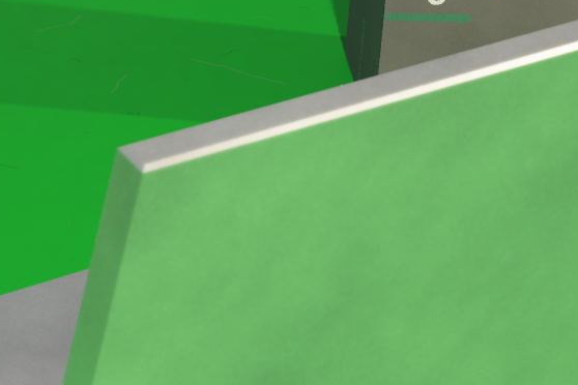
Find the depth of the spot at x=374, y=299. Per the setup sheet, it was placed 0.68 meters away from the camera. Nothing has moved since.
0.68 meters
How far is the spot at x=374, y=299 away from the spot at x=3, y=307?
0.334 meters
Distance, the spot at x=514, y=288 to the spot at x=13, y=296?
0.321 meters
